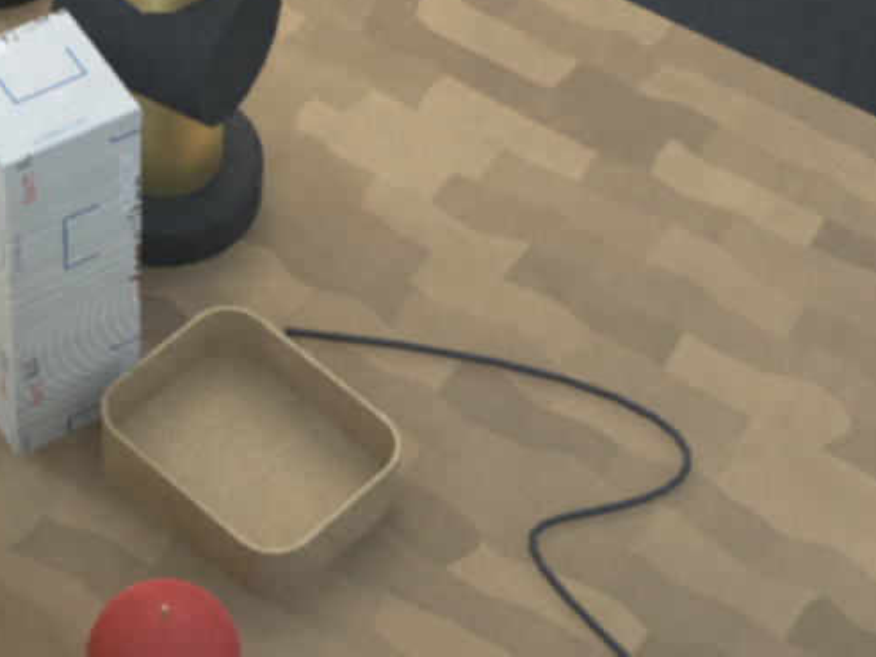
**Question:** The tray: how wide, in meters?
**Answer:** 0.14

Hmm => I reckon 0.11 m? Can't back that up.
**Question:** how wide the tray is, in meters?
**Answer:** 0.14

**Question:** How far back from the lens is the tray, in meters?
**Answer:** 1.38

